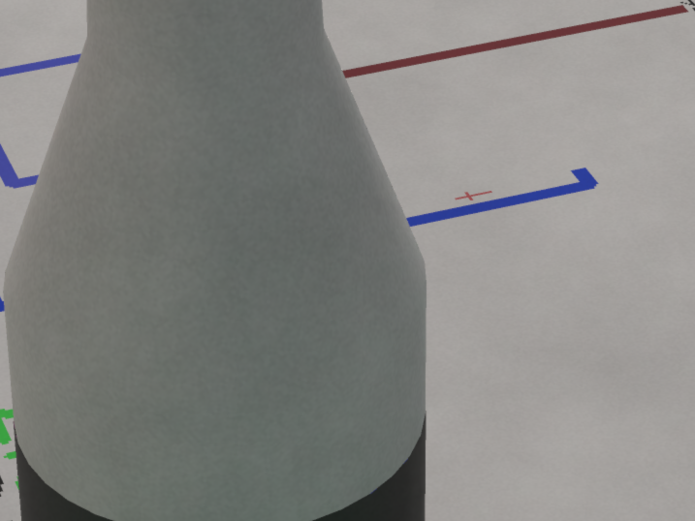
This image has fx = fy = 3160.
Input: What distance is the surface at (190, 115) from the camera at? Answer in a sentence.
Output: The camera is 16.3 inches from the surface at (190, 115).
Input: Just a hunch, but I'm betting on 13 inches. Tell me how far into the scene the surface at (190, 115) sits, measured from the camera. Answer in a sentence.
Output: The surface at (190, 115) sits about 16.3 inches away.
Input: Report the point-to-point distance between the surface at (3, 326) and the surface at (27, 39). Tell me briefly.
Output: Just about 4.9 inches.
